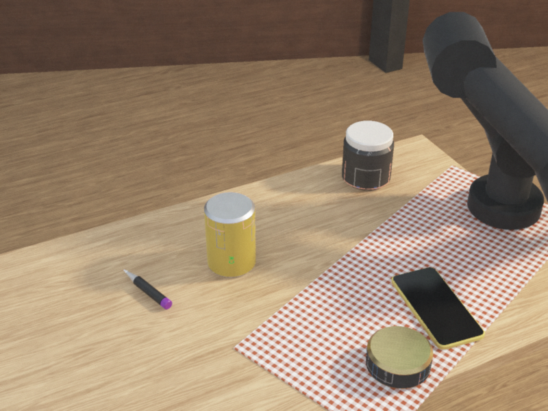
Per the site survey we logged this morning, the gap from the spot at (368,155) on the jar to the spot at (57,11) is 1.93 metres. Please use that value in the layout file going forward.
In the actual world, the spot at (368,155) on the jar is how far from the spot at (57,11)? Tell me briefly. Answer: It's 1.93 metres.
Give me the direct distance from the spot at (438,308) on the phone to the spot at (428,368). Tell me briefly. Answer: I get 0.1 metres.
